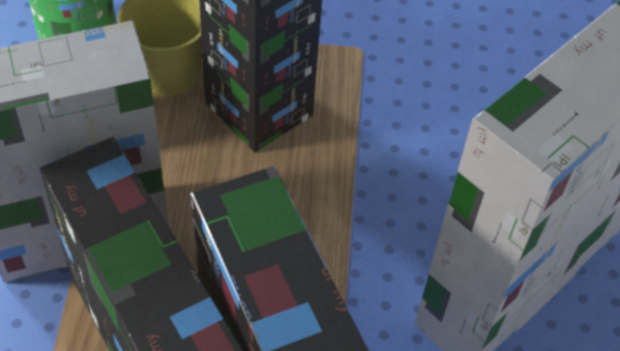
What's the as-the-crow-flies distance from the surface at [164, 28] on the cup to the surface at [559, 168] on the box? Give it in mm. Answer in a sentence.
In the real scene, the surface at [164, 28] on the cup and the surface at [559, 168] on the box are separated by 502 mm, point to point.
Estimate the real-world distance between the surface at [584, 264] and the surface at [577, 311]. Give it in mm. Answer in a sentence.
In the real scene, the surface at [584, 264] and the surface at [577, 311] are separated by 43 mm, point to point.
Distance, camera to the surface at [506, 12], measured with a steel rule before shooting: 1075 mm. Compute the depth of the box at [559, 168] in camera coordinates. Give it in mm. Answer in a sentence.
In camera coordinates, the box at [559, 168] has a depth of 615 mm.
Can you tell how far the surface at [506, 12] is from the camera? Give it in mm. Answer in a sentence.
Relative to the camera, the surface at [506, 12] sits at a depth of 1075 mm.
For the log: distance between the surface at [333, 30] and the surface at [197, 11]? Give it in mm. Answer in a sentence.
From the surface at [333, 30] to the surface at [197, 11] it is 155 mm.
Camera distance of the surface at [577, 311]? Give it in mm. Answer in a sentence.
The distance from the camera to the surface at [577, 311] is 878 mm.
